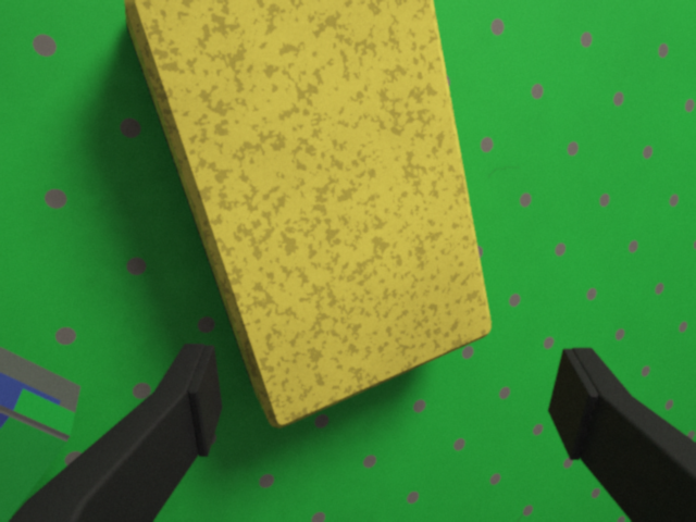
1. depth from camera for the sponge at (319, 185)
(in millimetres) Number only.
131
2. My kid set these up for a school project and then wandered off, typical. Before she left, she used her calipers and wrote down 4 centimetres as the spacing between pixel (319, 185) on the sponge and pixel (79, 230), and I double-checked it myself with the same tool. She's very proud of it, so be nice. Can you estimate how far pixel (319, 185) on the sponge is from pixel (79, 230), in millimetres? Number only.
40
